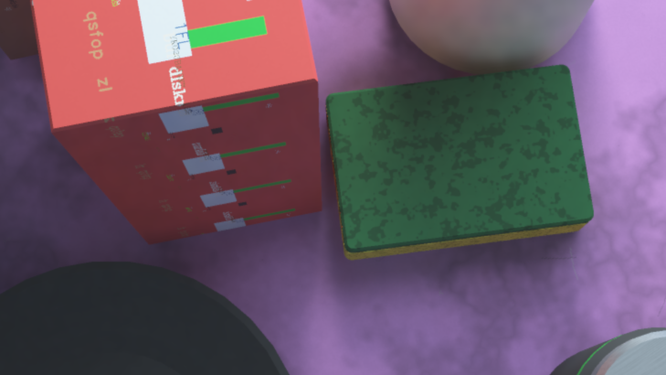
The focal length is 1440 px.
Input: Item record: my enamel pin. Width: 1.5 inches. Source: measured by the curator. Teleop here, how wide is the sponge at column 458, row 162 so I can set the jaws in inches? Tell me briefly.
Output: 2.5 inches, roughly.
